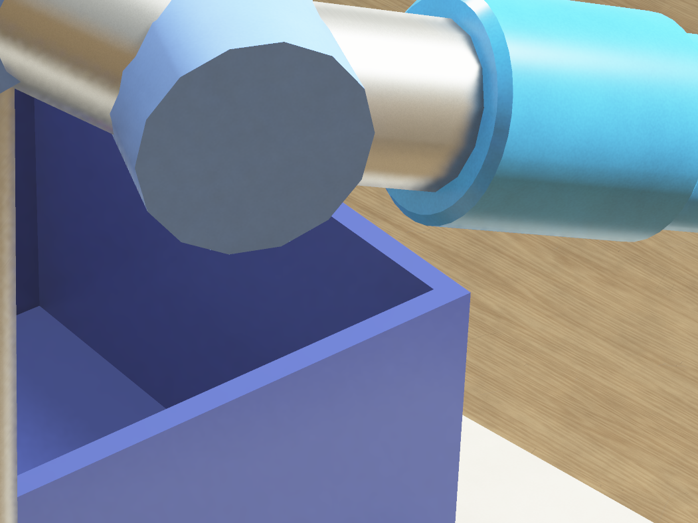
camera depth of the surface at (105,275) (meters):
1.483
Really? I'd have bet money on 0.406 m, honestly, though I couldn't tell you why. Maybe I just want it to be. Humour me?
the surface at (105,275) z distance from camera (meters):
1.483
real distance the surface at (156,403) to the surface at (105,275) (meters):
0.063
